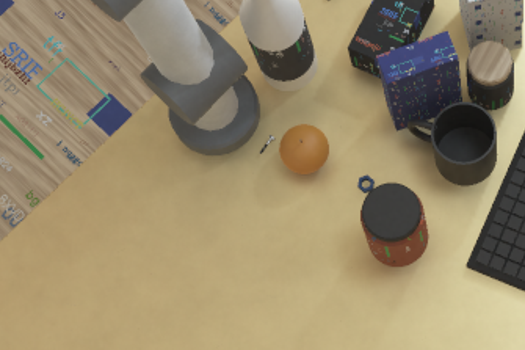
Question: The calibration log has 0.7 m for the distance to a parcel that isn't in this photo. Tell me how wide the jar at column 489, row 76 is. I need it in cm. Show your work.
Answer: Depth ≈ 209.0 cm
Endpoints: (467, 75), (513, 75)
Size in the image = 513 − 467 = 46 px
Focal length ≈ 1660 px
Real size = depth × size in the image ÷ focal length = 209.0 × 46 ÷ 1660 = 5.8 cm
